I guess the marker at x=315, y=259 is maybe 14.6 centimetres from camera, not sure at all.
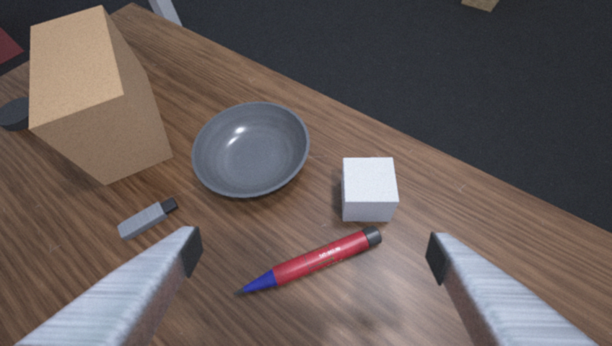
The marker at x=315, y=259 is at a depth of 22.8 centimetres.
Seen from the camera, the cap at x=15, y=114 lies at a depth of 34.4 centimetres.
